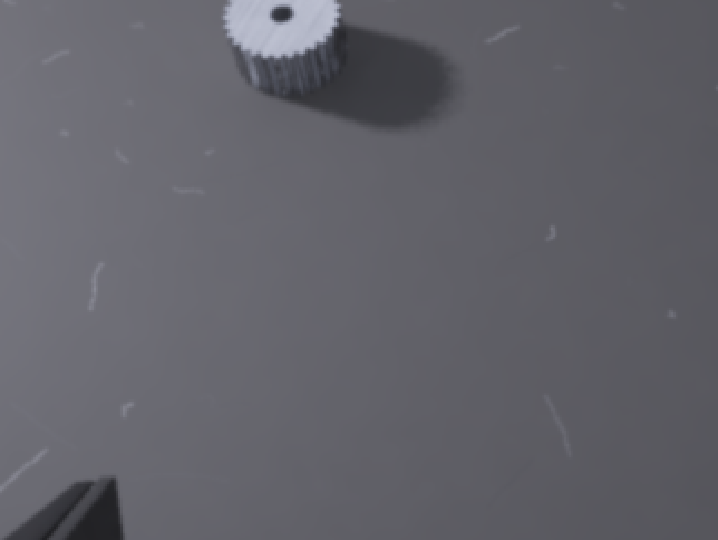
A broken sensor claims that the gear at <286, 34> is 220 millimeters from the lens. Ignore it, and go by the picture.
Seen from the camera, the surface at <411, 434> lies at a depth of 174 millimeters.
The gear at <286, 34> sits 211 millimeters from the camera.
